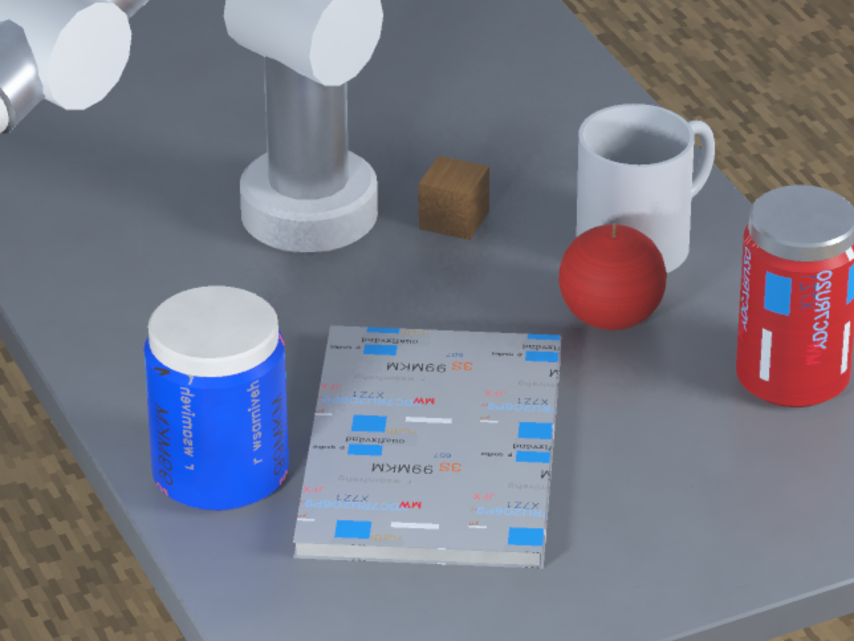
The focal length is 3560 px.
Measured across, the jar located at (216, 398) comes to 0.09 metres.
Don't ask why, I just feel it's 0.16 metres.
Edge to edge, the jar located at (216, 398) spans 0.09 metres.
